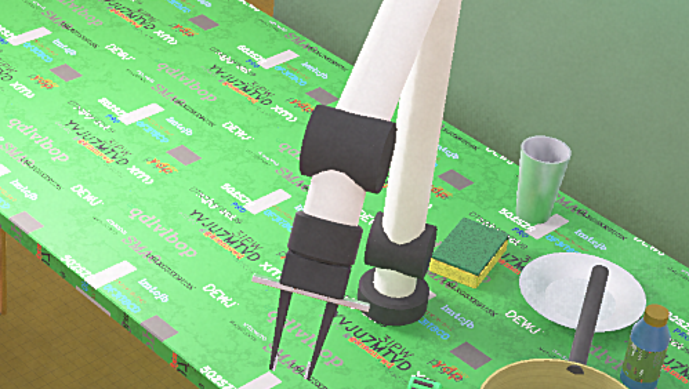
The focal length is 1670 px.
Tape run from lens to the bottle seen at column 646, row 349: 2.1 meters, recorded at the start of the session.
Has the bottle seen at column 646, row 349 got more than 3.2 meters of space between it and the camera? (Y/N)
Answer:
N
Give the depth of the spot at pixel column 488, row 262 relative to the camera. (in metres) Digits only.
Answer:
2.29
